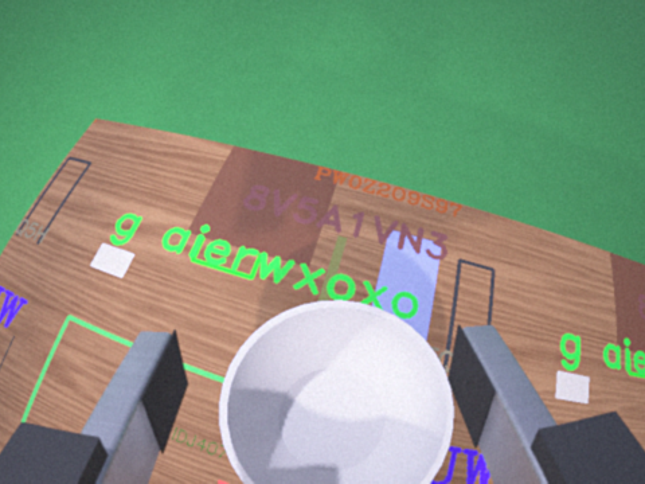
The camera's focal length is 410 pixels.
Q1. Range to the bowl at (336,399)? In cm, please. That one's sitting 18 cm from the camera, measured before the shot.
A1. 18 cm.

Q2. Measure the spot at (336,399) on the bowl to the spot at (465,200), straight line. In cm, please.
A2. 94.8 cm.

